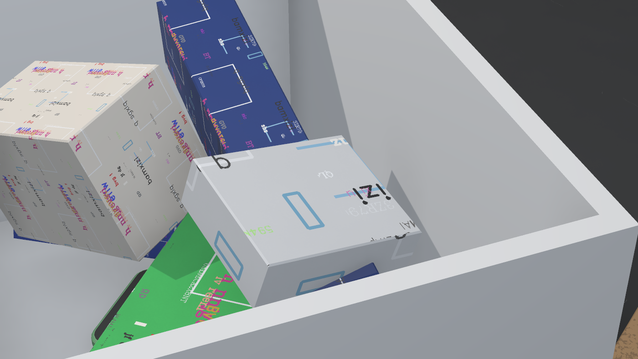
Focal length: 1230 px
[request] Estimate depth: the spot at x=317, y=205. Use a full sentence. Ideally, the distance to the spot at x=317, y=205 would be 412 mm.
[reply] Along the camera's viewing axis, the spot at x=317, y=205 is 548 mm out.
